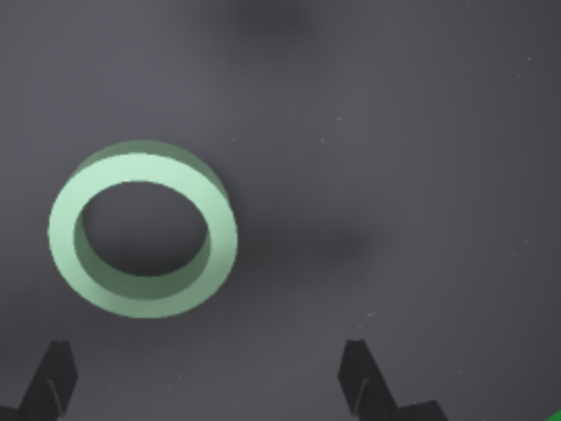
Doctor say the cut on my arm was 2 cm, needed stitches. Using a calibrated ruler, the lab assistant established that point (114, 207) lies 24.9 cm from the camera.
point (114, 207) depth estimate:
24.9 cm
